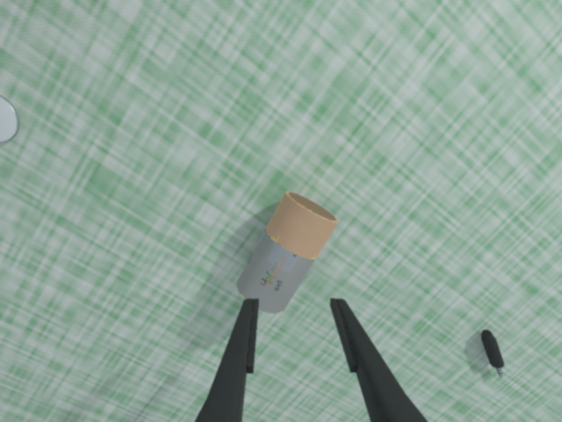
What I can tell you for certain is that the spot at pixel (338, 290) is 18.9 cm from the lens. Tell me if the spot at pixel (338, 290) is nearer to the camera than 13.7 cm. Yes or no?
no
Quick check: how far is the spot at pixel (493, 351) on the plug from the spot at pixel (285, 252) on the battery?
18.4 cm
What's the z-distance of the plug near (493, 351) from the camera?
20.1 cm
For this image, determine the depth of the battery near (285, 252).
14.2 cm
